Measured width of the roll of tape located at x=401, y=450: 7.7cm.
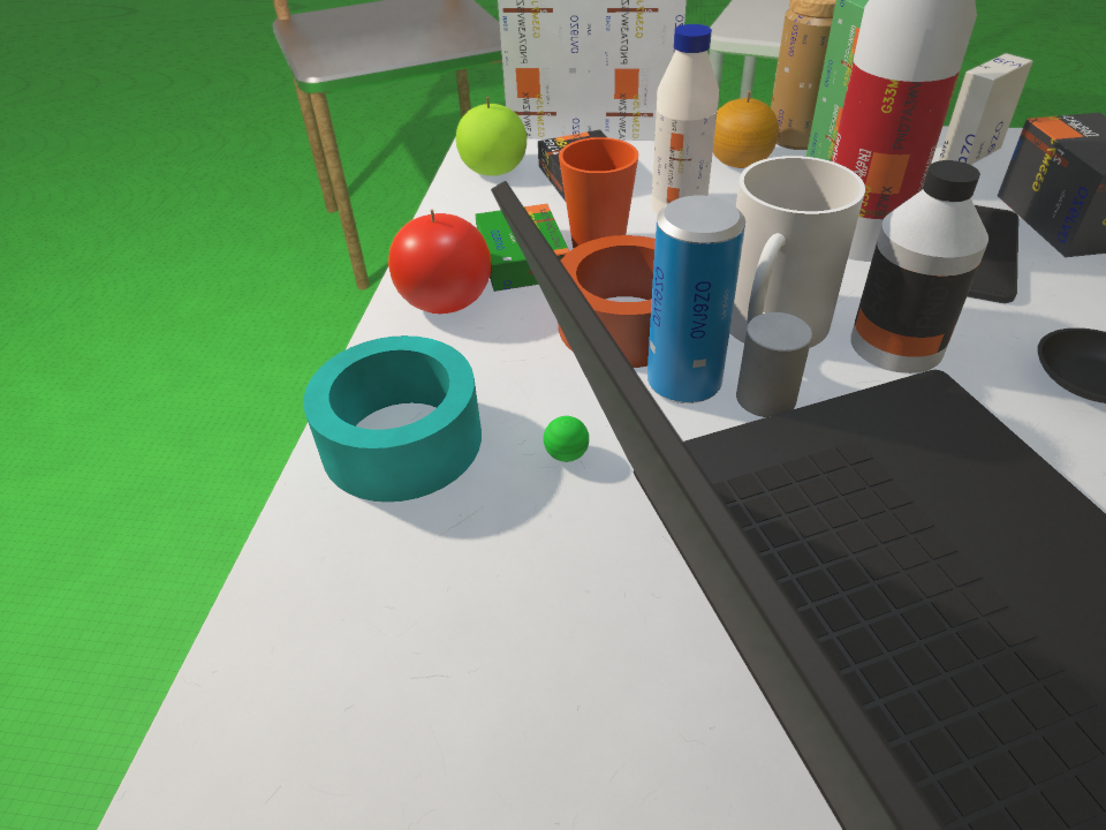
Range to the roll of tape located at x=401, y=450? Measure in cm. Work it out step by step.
Actual span = 7.7 cm (as stated)
Edge pixels: (314, 441), (476, 395)
Span in pixels = √((476 − 314)² + (441 − 395)²) = 168 px
Focal length ≈ 790 px
Distance from the camera = focal length × actual span ÷ span in pixels = 790 × 7.7 ÷ 168 = 36.2 cm
